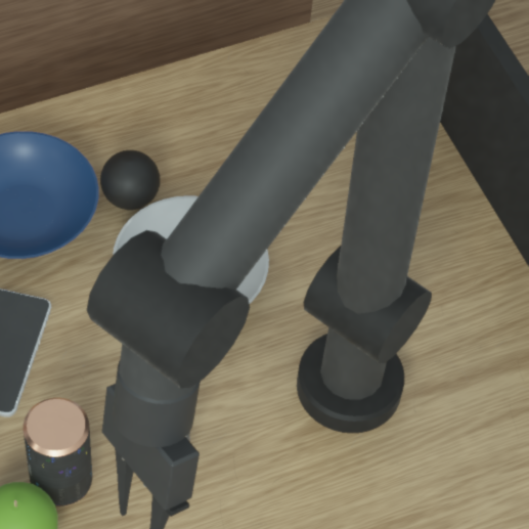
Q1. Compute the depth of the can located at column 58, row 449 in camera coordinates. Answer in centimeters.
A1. About 160 centimeters.

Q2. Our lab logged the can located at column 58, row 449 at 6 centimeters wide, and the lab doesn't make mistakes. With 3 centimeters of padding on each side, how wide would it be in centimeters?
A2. 12 centimeters.

